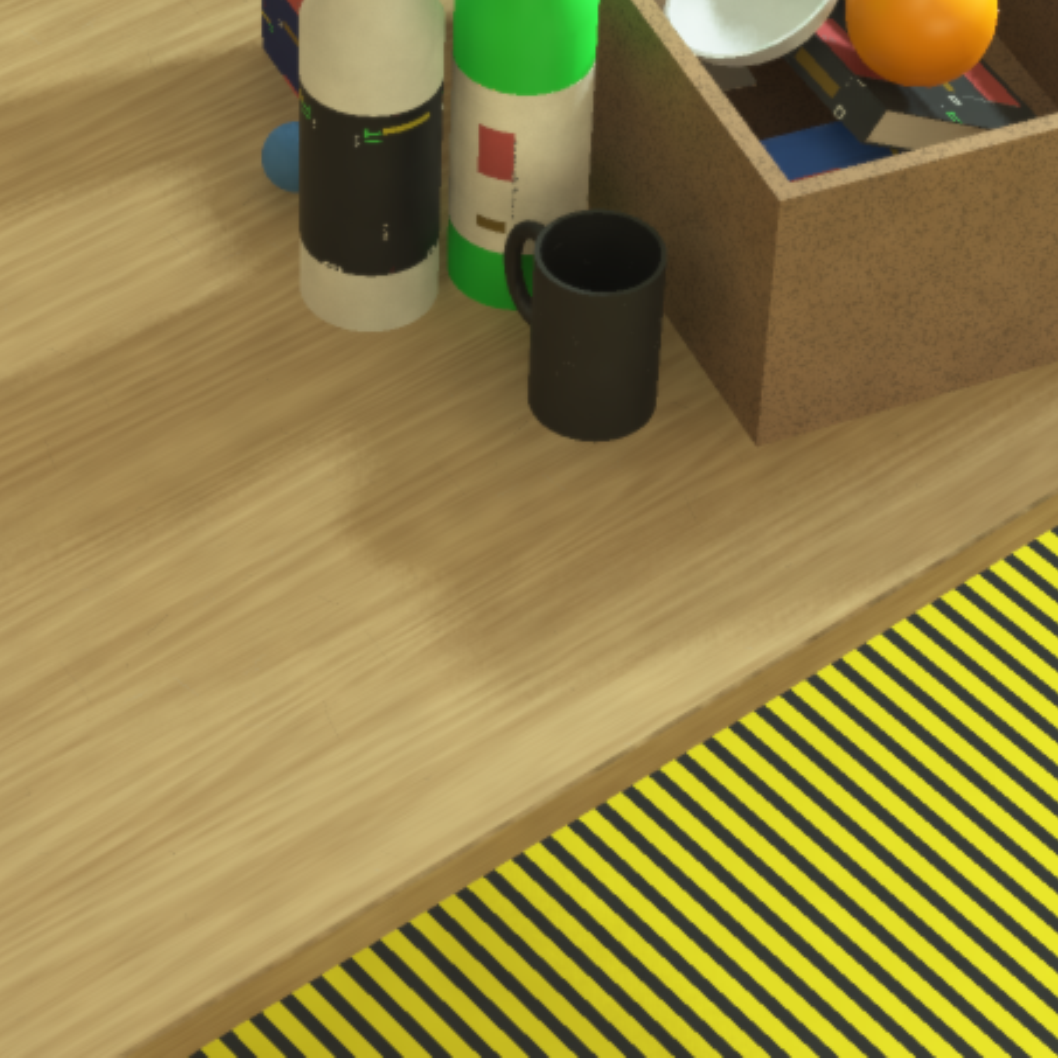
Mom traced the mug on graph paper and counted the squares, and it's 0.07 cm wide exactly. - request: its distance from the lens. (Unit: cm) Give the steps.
0.07 cm can't be right, so I'll go by the picture.
True span: about 6.7 cm
Endpoints: (531, 325), (659, 325)
Span in the image = 659 - 531 = 128 px
Focal length: about 4200 px
Depth = focal length * true span / span in the image = 4200 * 6.7 / 128 = 219.8 cm
